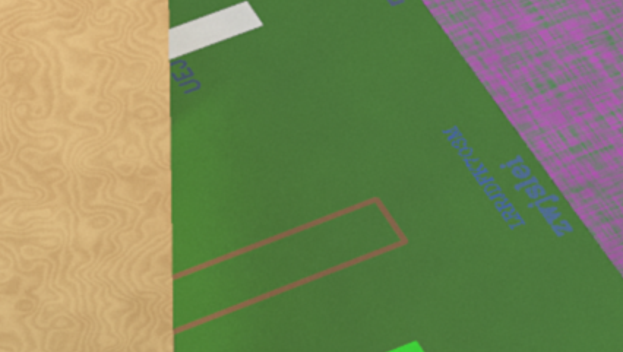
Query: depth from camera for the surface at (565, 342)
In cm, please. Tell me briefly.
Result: Maybe 223 centimetres.
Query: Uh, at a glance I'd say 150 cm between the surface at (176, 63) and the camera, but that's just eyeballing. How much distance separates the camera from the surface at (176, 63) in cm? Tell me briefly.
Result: Close to 235 centimetres.
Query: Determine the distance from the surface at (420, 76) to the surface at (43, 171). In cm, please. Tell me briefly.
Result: I'd say 59 centimetres.
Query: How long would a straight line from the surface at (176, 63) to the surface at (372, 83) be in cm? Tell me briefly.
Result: My estimate is 11 centimetres.
